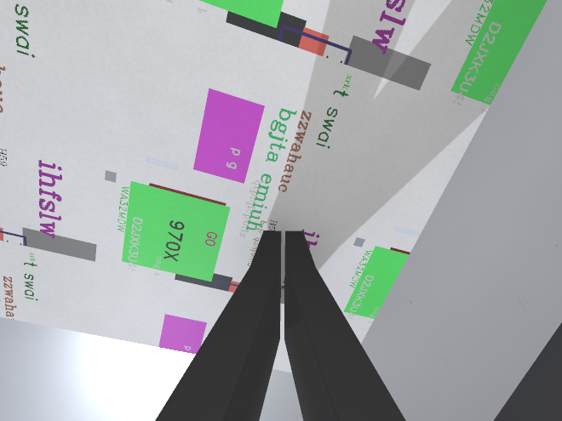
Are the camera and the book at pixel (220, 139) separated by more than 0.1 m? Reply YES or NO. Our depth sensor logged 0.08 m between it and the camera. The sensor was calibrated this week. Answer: NO
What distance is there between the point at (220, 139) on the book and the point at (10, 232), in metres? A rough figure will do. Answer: 0.07
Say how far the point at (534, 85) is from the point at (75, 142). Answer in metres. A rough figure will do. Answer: 0.14
